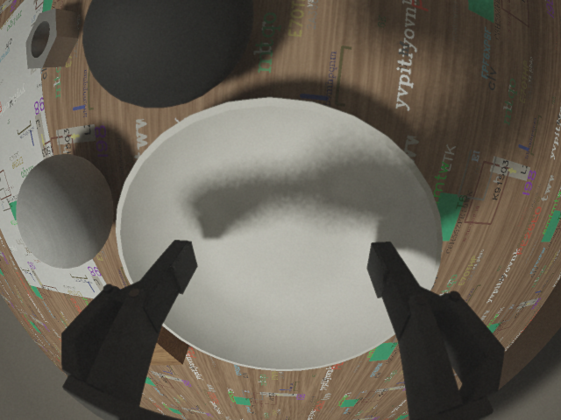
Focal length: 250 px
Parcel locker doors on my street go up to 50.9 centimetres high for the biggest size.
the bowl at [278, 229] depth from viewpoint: 13.8 centimetres
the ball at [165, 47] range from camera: 5.2 centimetres
